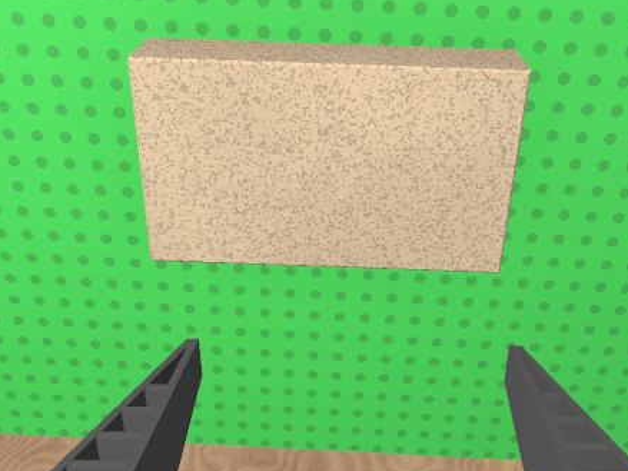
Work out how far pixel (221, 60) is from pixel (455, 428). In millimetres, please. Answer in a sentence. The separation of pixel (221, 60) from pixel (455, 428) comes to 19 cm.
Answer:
I get 190 millimetres.
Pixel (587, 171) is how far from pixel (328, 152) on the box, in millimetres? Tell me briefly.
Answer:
Straight line: 96 millimetres.
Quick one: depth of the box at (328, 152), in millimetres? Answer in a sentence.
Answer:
The camera is 226 millimetres from the box at (328, 152).
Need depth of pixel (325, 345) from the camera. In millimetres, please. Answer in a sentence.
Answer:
That's 294 millimetres.
